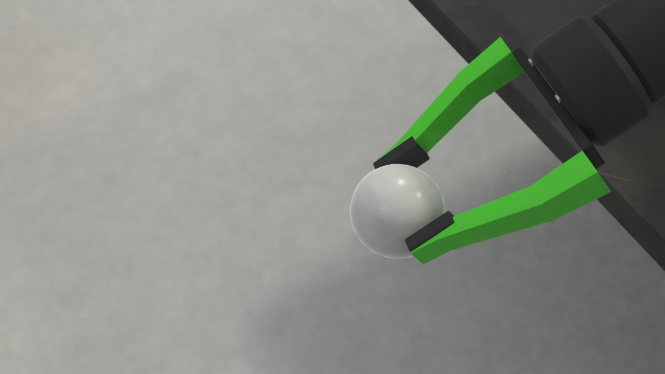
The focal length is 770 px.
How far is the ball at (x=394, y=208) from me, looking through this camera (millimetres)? About 435 mm.
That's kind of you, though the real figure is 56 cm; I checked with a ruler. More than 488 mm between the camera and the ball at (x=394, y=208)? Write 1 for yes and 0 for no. 1
